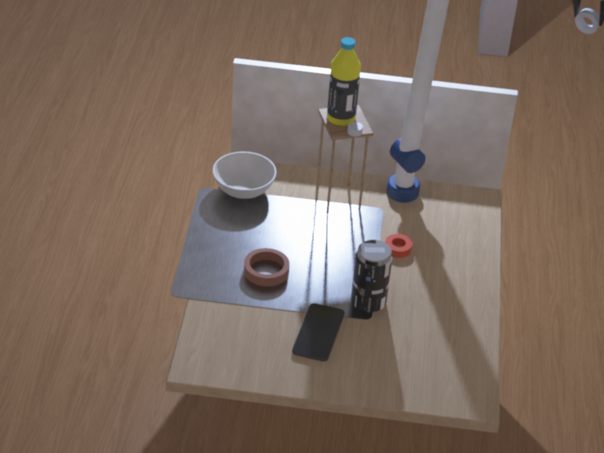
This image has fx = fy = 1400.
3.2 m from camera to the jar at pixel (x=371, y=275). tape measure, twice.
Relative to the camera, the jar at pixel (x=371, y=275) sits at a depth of 3.2 m.
